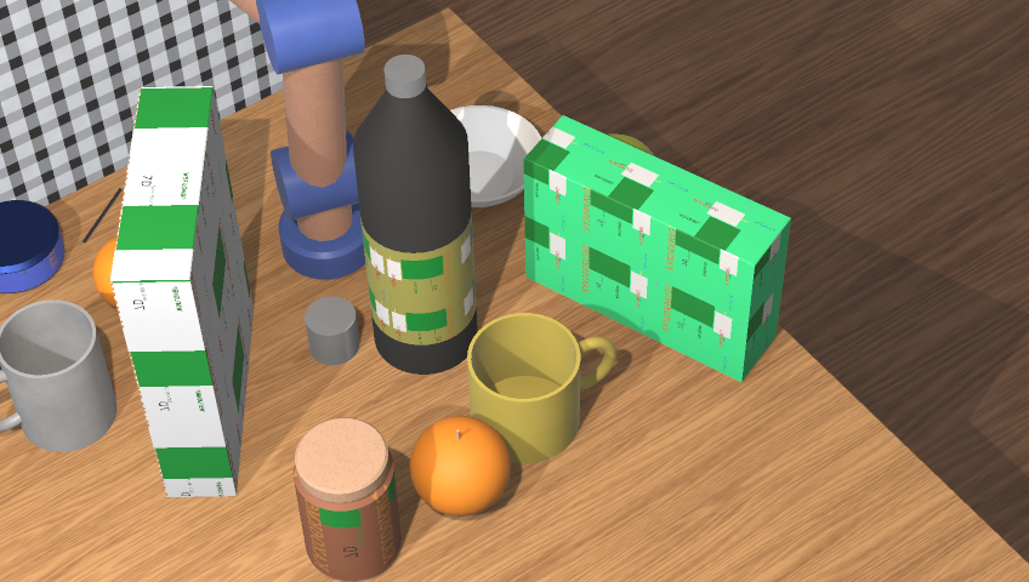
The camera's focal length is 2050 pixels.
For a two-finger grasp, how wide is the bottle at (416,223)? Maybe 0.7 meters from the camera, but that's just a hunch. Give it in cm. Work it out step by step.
Depth ≈ 159.5 cm
Opposite edges: (360, 217), (471, 211)
Size in the image = √((471 − 360)² + (217 − 211)²) = 111 px
Physical size = depth × size in the image ÷ focal length = 159.5 × 111 ÷ 2050 = 8.6 cm
